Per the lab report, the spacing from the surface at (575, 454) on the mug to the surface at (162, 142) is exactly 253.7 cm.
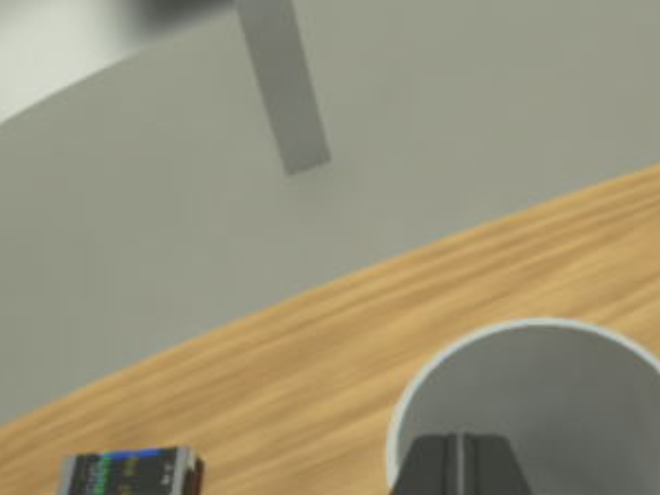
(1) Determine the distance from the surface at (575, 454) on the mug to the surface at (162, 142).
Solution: 253.7 cm
